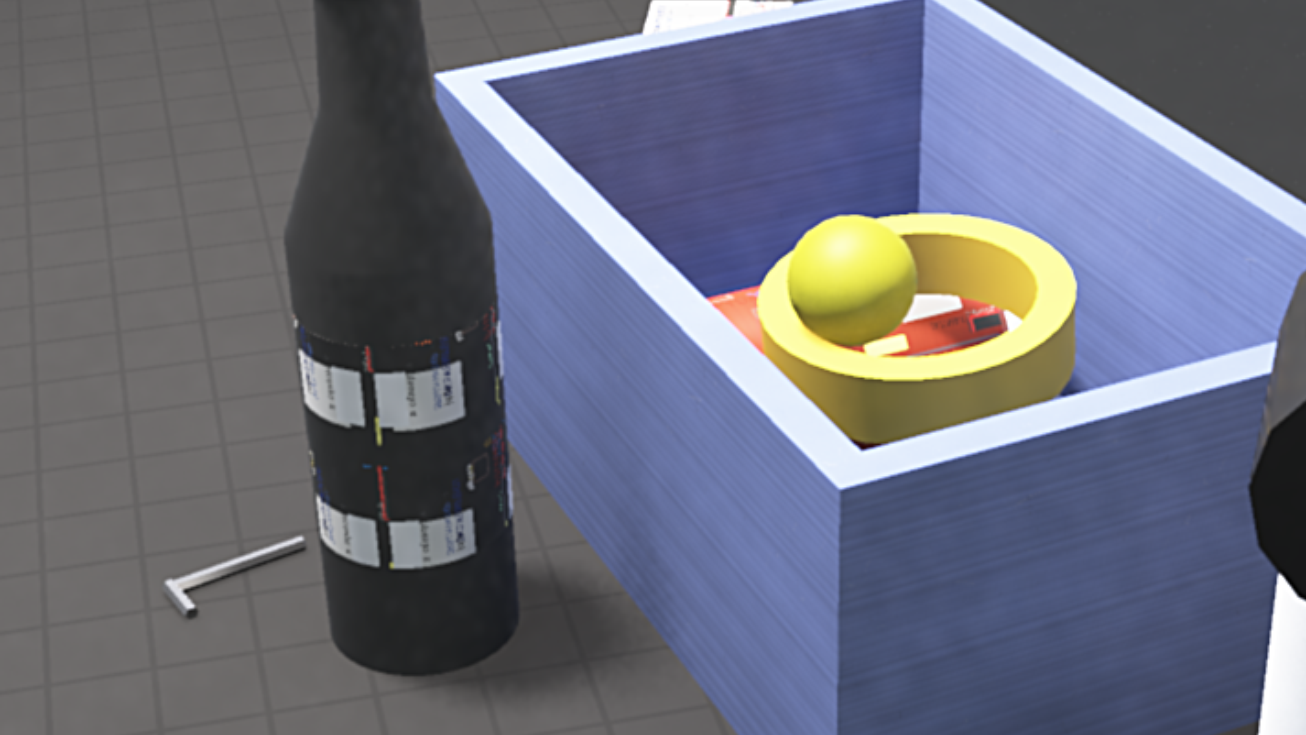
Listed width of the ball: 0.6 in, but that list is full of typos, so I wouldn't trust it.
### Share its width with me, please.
1.5 in

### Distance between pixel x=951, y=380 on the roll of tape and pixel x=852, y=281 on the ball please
1.6 in

